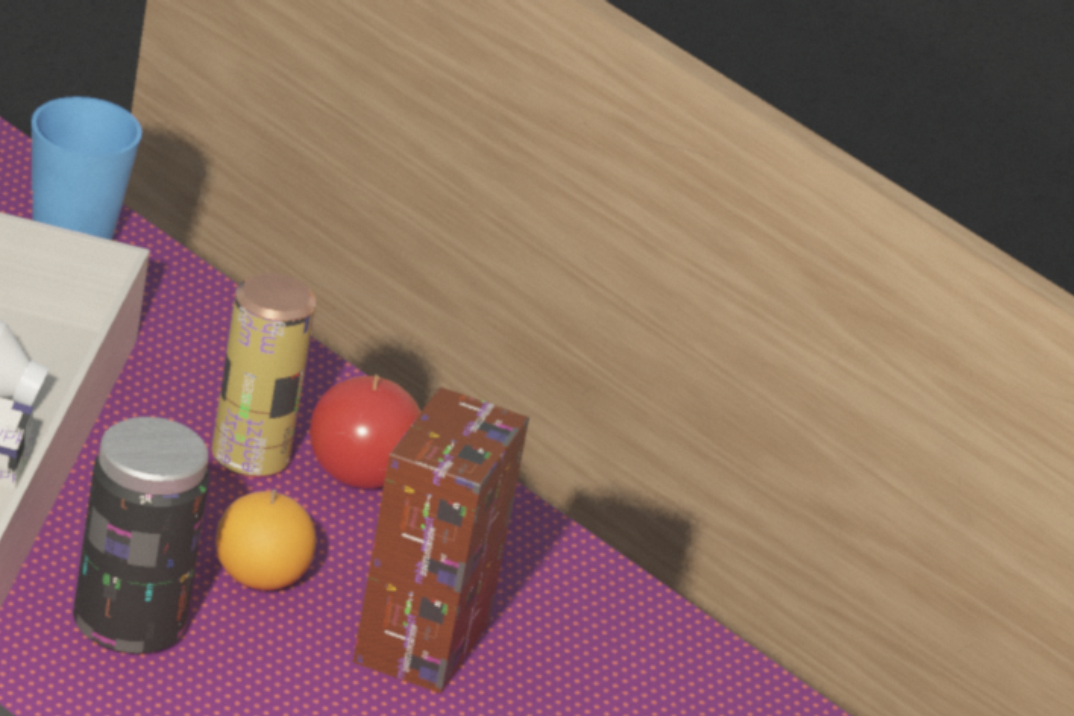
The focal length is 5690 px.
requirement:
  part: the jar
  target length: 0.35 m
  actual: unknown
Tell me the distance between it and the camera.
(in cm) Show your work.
Real size ≈ 15.2 cm
Opposite edges: (123, 653), (159, 419)
Size in the image = √((159 - 123)² + (653 - 419)²) = 237 px
Depth = focal length × real size / size in the image = 5690 × 15.2 / 237 = 364.9 cm
